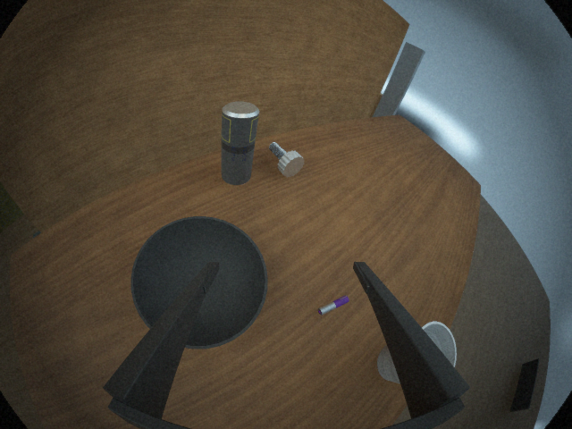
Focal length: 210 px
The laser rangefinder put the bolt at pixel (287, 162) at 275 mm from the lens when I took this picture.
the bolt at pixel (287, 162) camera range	275 mm.
